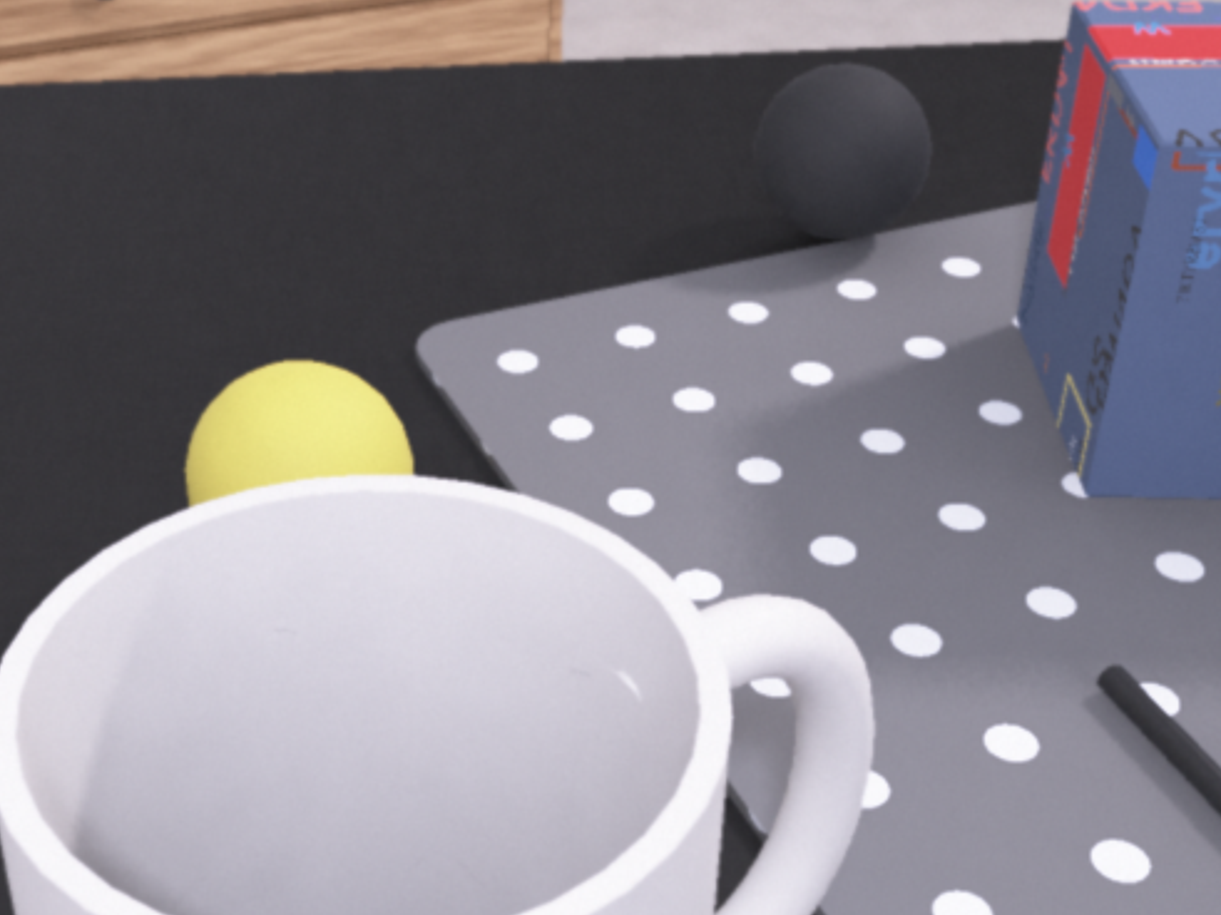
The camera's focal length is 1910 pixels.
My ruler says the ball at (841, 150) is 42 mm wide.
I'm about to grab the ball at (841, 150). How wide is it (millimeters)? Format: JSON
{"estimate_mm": 42}
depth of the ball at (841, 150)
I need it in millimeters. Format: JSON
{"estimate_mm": 453}
